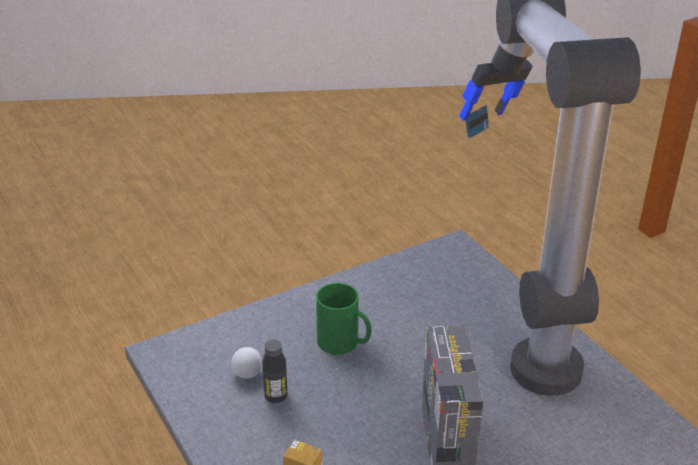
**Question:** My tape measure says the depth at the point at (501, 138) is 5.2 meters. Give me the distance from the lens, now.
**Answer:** 5.2 meters

